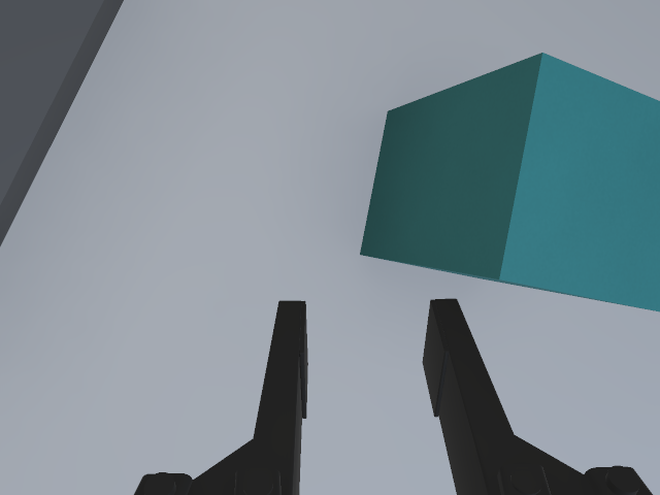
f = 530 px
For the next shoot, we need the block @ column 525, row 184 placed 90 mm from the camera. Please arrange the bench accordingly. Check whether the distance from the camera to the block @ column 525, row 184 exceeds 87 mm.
yes
